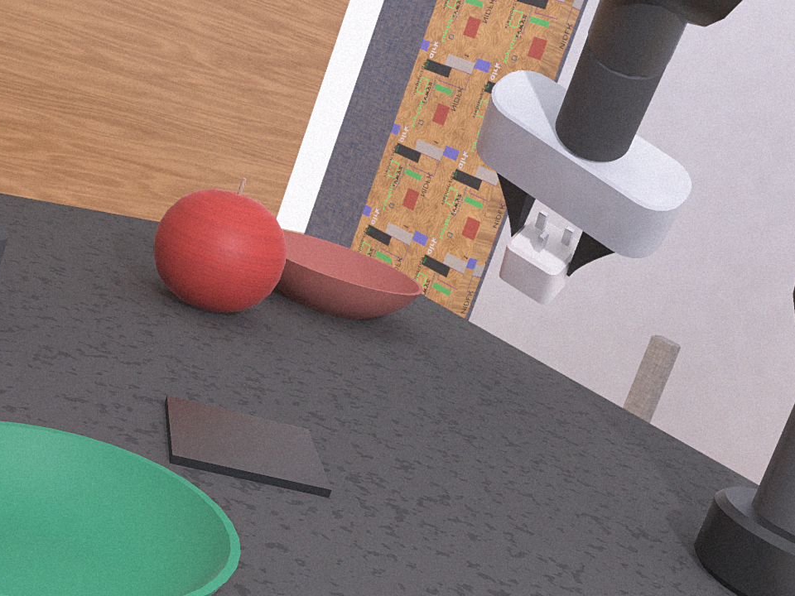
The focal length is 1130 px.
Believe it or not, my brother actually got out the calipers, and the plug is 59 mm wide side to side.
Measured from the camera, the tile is 554 mm away.
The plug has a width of 59 mm.
